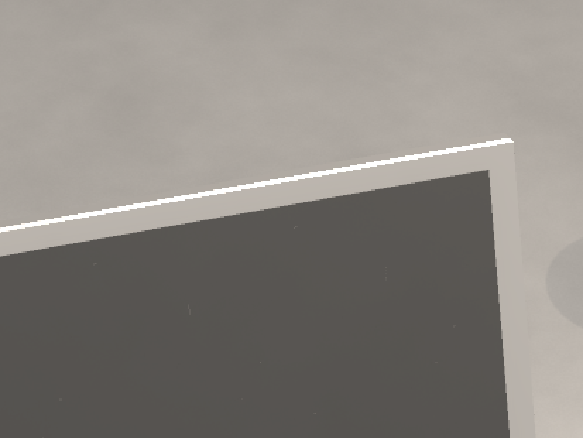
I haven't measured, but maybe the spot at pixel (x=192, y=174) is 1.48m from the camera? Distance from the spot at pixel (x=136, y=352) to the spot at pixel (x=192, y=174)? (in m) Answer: Approx. 0.32m.
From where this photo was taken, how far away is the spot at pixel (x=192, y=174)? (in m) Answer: Approx. 1.55m.
